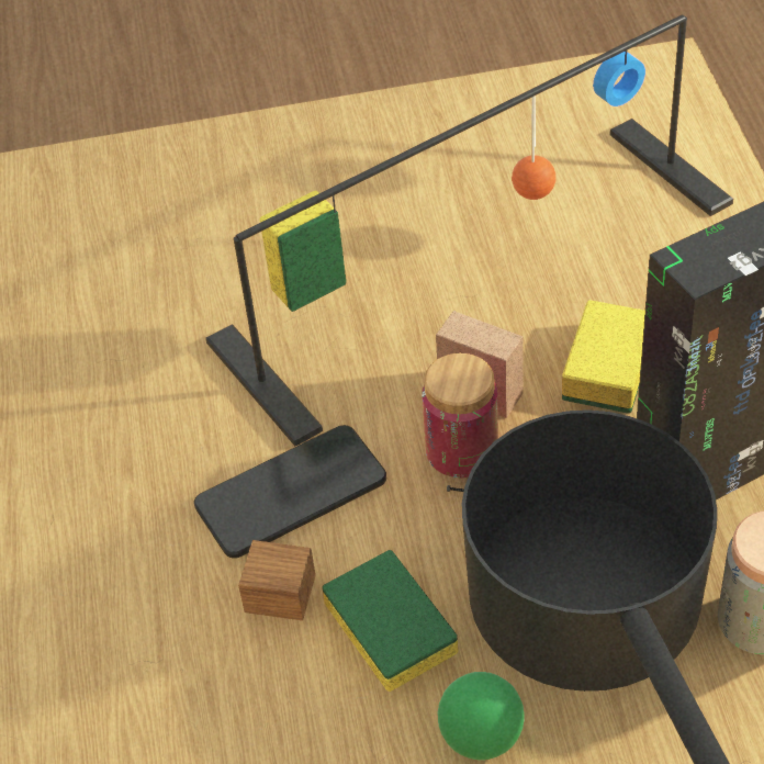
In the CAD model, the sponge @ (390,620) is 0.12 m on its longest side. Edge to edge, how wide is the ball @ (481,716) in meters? 0.07 m
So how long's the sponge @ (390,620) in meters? 0.12 m
